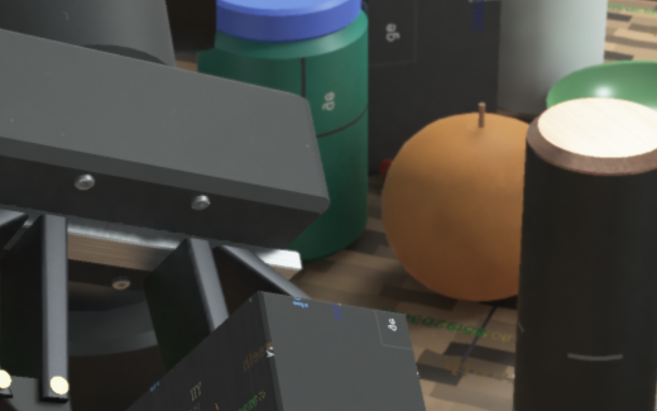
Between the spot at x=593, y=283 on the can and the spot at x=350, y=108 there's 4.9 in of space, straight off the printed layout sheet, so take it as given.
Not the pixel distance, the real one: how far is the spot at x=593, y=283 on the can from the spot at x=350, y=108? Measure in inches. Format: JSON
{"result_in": 4.9}
